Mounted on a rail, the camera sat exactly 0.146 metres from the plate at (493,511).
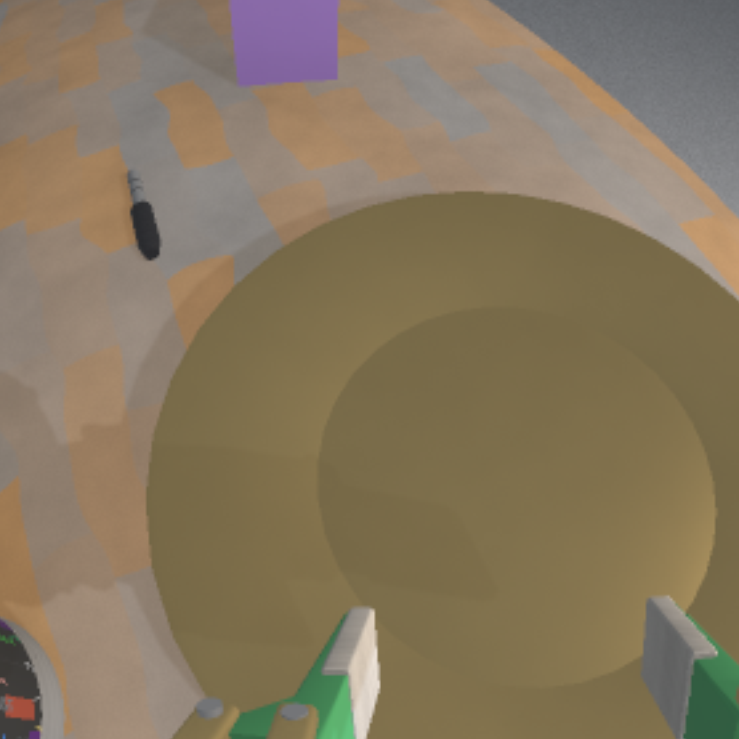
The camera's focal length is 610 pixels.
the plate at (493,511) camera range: 0.146 metres.
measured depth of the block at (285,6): 0.224 metres.
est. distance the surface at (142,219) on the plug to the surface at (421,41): 0.175 metres.
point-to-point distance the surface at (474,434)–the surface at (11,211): 0.197 metres.
